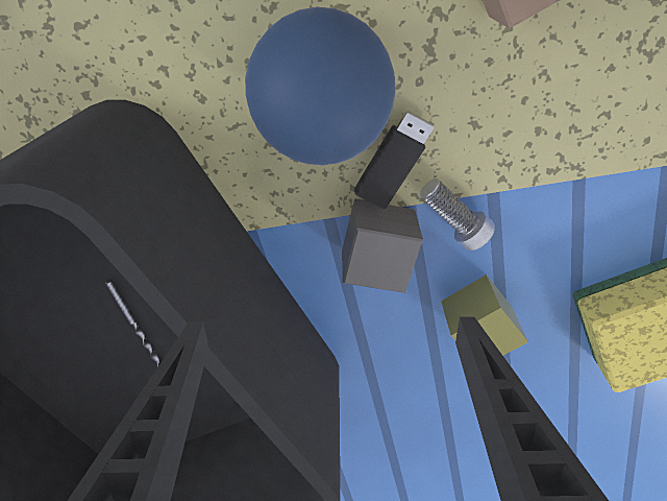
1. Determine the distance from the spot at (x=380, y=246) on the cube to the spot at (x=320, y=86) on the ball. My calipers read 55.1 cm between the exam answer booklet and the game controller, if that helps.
~8.5 cm
